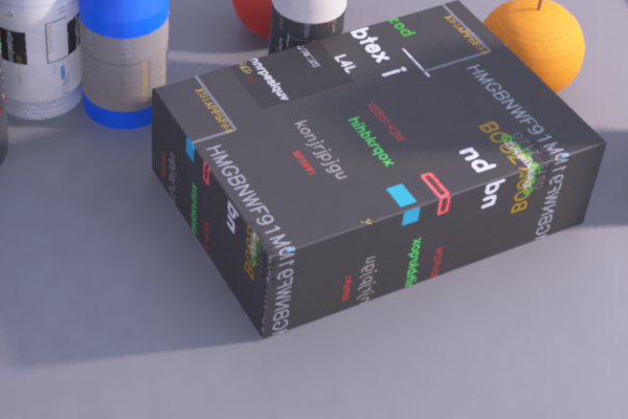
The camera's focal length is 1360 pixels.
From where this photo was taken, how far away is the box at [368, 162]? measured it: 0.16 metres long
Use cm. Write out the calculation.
True size ≈ 16.0 cm (given)
Opposite edges: (186, 221), (551, 89)
Apparent size = √((551 − 186)² + (221 − 89)²) = 388 px
Distance = focal length × true size / apparent size = 1360 × 16.0 / 388 = 56.1 cm
